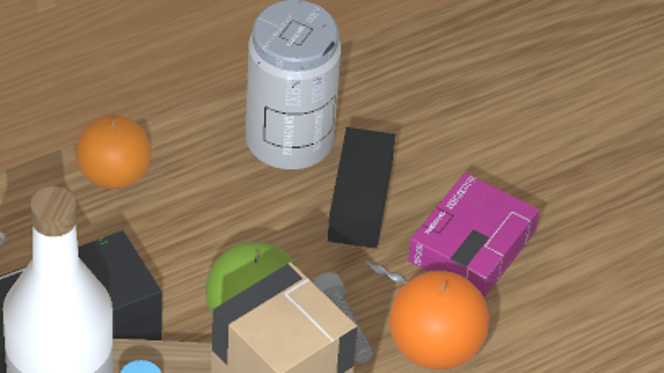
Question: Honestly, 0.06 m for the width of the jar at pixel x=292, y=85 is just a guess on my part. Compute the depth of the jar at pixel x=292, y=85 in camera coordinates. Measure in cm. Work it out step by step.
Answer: Physical size ≈ 7.0 cm
Opposite edges: (248, 82), (336, 86)
Apparent size = √((336 - 248)² + (86 - 82)²) = 88 px
Focal length ≈ 2810 px
Distance from the camera = focal length · physical size / apparent size = 2810 · 7.0 / 88 = 223.5 cm
